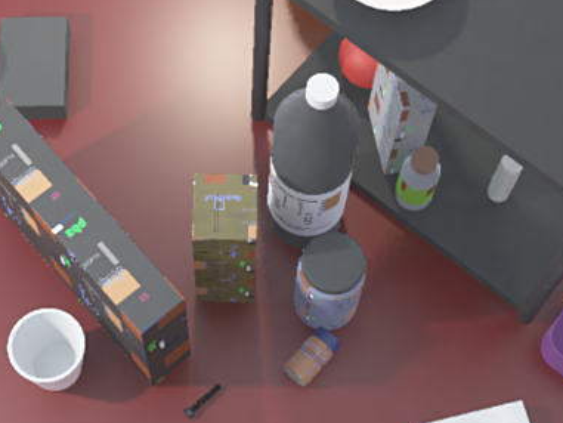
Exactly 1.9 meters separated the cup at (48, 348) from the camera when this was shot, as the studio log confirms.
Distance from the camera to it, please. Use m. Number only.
1.9
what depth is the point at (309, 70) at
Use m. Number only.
2.1
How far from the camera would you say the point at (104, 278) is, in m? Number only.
1.7
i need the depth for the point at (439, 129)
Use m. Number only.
2.1
